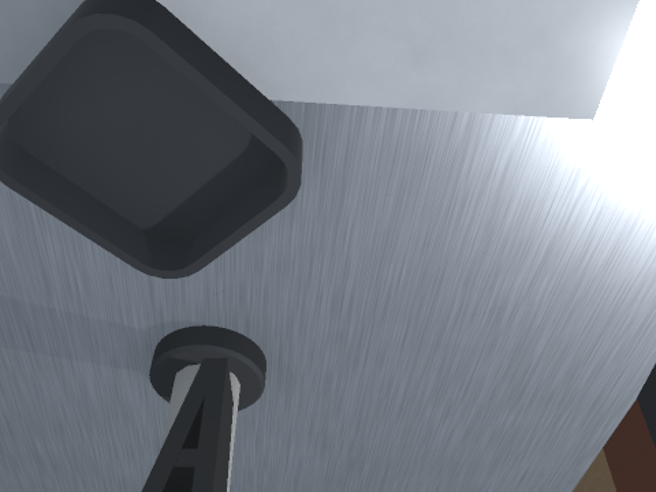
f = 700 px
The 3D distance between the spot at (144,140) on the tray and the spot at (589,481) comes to 91.9 in.
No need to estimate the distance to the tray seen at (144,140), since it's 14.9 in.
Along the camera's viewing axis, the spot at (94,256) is 17.5 in out.
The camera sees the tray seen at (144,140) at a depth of 14.9 in.
